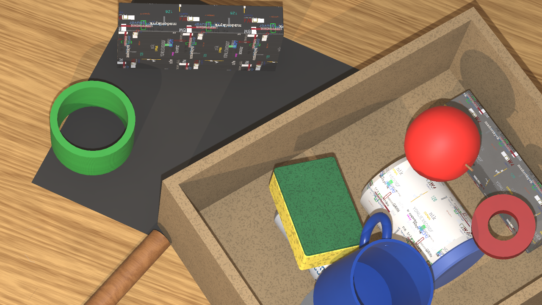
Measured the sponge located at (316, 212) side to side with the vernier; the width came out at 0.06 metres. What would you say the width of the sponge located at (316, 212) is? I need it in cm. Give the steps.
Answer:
Actual size = 6.0 cm, as given
There's nothing to calculate: the width is 6.0 cm.
